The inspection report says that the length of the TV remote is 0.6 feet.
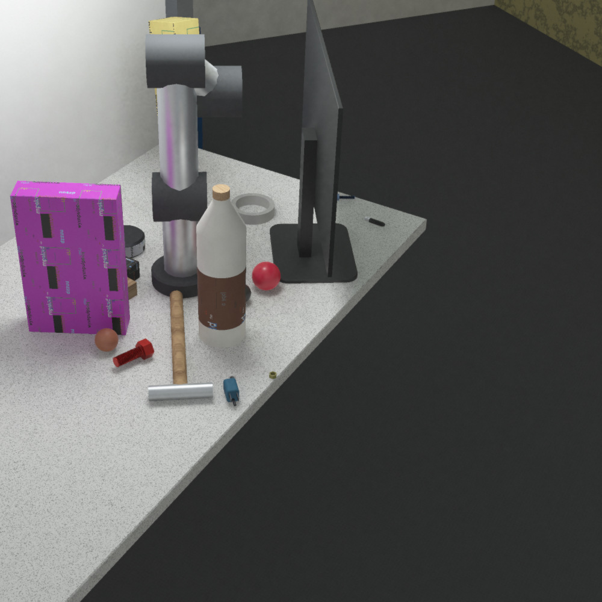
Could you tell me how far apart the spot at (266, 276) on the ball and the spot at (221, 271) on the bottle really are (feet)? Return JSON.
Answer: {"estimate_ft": 0.7}
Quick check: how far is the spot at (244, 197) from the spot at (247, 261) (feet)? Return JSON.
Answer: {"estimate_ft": 0.8}
